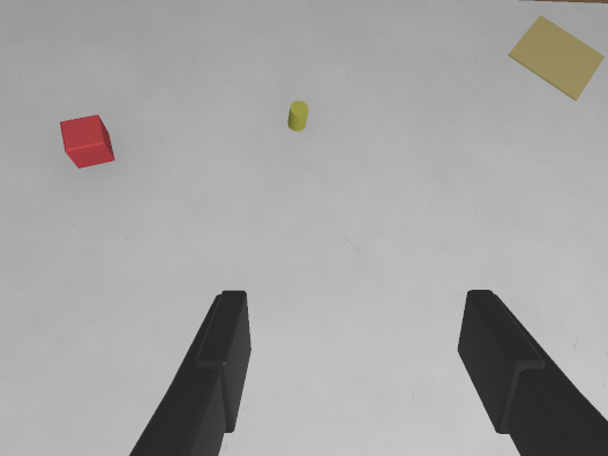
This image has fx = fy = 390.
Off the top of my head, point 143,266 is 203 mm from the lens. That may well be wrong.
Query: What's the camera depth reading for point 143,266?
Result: approximately 284 mm
